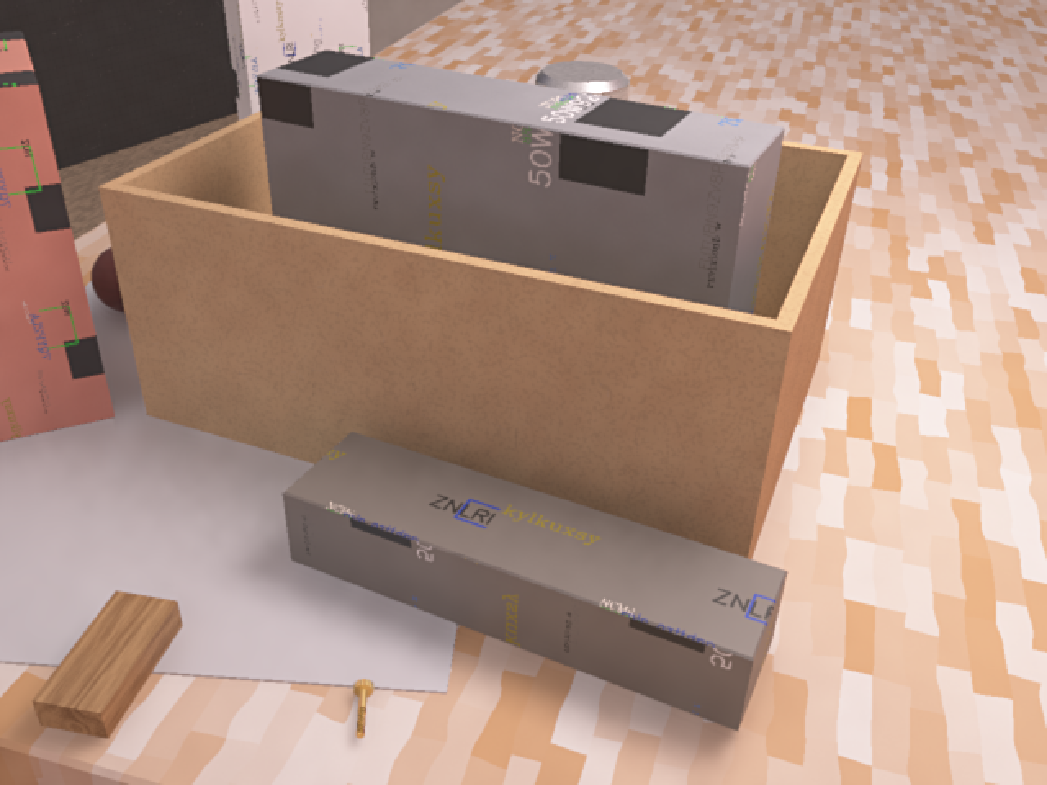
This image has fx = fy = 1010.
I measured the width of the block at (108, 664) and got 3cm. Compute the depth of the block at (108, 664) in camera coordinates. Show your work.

Actual size ~ 3.0 cm (as stated)
Opposite edges: (77, 641), (142, 685)
Size in the image = sqrt((142 - 77)**2 + (685 - 641)**2) = 78 px
Distance from the camera = focal length * actual size / size in the image = 1010 * 3.0 / 78 = 38.8 cm
